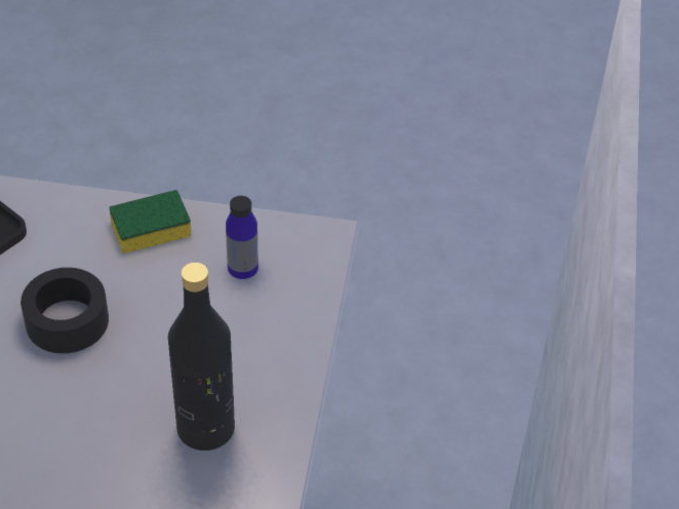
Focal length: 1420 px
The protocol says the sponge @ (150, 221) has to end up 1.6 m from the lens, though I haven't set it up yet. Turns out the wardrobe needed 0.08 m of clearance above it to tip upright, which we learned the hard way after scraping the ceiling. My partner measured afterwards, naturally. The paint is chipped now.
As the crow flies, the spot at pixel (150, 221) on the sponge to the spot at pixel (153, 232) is 0.02 m.
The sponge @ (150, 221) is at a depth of 2.04 m.
